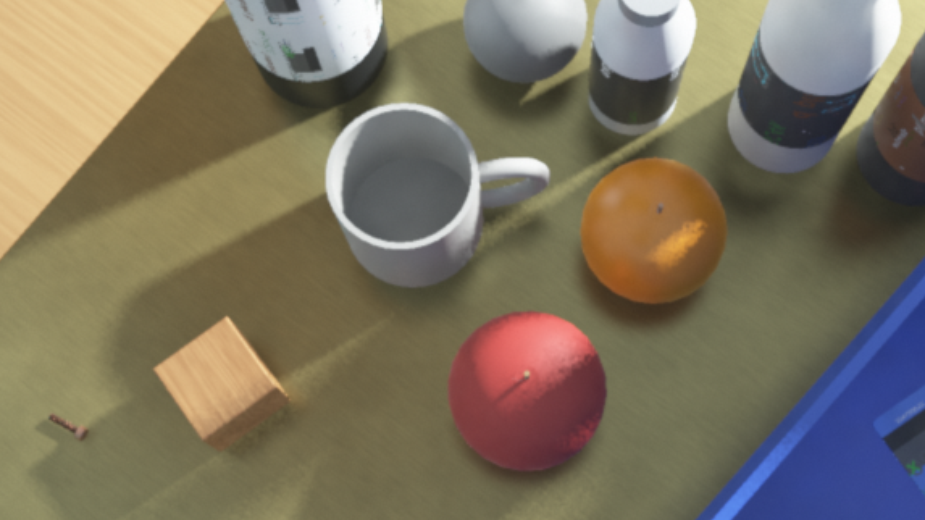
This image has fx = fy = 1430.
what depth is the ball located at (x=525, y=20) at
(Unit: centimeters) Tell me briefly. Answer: 74cm.
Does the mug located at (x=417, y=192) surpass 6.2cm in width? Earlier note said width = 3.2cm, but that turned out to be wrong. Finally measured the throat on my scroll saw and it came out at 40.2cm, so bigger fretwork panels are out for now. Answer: Yes.
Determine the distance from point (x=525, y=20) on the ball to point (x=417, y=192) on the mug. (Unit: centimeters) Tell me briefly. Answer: Approximately 11.2cm.
